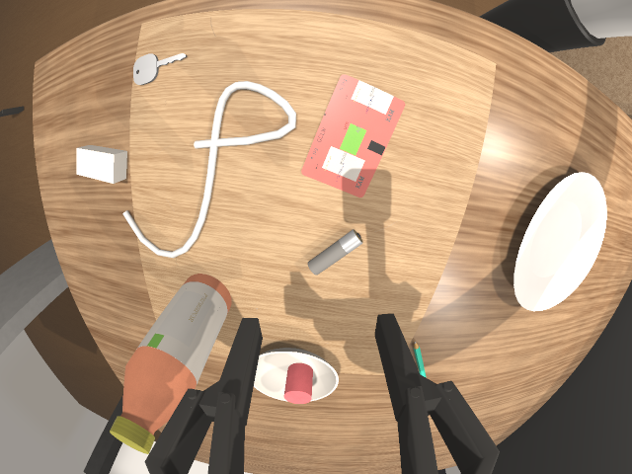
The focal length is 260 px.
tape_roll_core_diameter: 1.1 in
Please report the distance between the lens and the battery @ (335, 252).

Approximately 8.4 in.

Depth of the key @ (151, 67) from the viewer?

Maybe 6.3 in.

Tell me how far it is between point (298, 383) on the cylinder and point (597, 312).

Roughly 22.1 in in a straight line.

